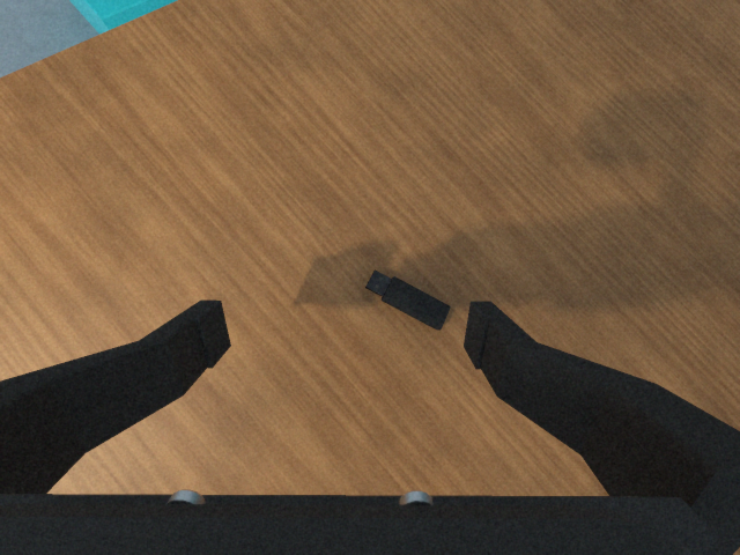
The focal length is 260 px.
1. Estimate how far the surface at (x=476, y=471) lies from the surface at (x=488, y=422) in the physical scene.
27mm.
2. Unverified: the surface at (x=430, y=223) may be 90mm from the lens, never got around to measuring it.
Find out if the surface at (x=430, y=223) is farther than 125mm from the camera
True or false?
True.
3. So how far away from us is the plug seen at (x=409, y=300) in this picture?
156mm.
